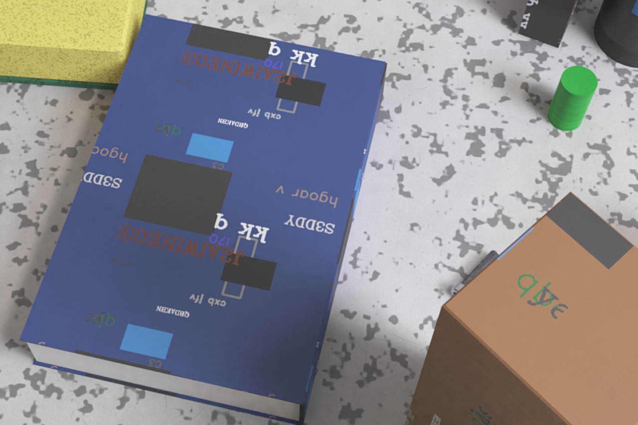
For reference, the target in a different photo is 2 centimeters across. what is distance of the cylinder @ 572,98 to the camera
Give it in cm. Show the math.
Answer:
Actual size ≈ 4.0 cm
Endpoints: (558, 128), (585, 67)
Size in the image = √((585 - 558)² + (128 - 67)²) = 67 px
Focal length ≈ 1090 px
Depth = focal length × actual size / size in the image = 1090 × 4.0 / 67 = 65.1 cm
